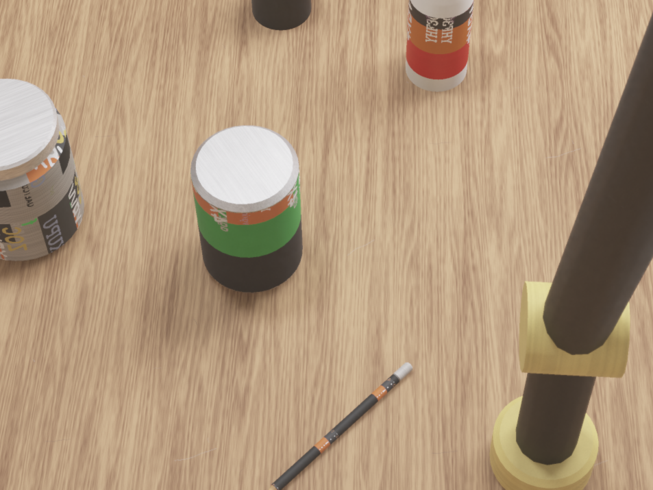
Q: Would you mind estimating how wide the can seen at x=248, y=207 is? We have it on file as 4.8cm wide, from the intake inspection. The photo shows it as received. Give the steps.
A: Real size ≈ 4.8 cm, as given
So the width is 4.8 cm.
